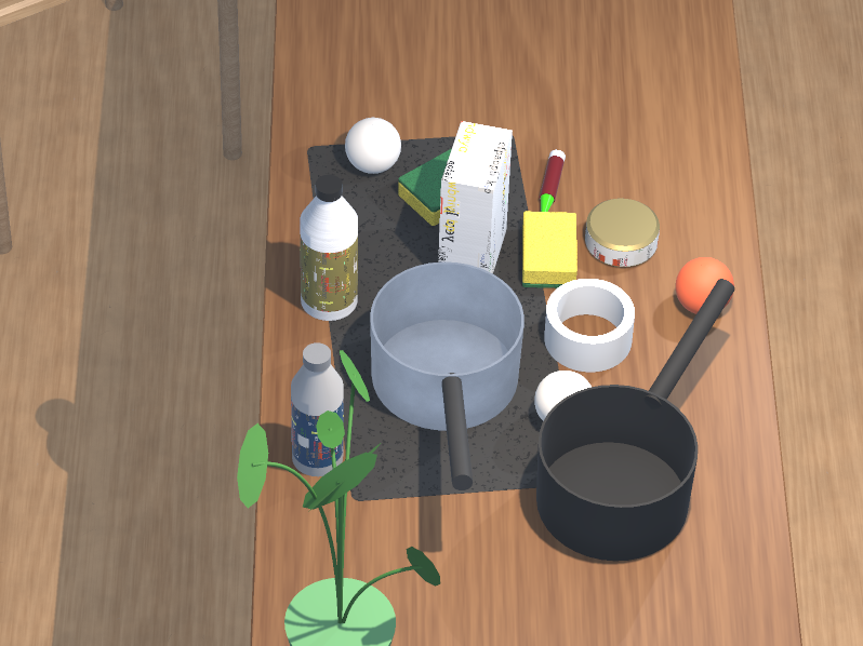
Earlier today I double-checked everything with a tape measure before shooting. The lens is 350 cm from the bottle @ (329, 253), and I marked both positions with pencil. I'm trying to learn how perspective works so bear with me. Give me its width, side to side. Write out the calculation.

Depth ≈ 350.0 cm (given)
Endpoints: (301, 247), (357, 247)
Span in the image = 357 - 301 = 56 px
Focal length ≈ 3120 px
Physical span = depth × span in the image / focal length = 350.0 × 56 / 3120 = 6.3 cm
